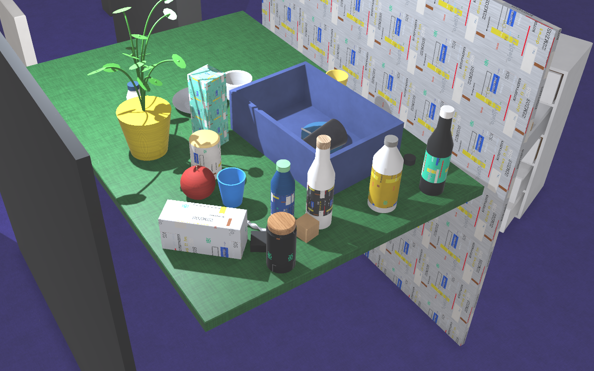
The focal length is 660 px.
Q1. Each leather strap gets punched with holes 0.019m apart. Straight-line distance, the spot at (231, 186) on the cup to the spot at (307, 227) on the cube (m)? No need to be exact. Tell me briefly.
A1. ~0.2m

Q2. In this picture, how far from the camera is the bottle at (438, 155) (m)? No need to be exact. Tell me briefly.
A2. Roughly 1.5m from the viewpoint.

